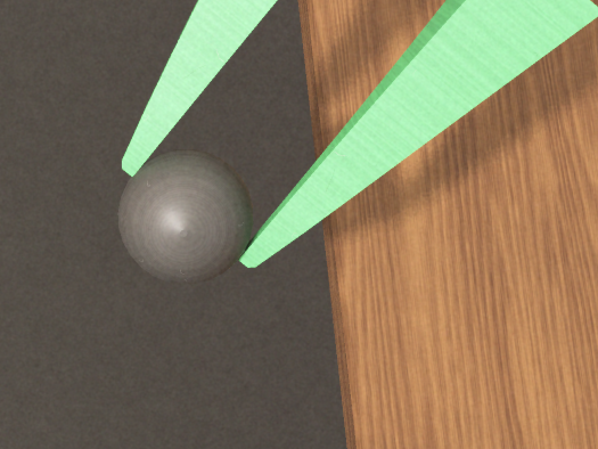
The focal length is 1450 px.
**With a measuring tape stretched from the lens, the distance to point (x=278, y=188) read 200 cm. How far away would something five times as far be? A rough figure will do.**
1000 cm

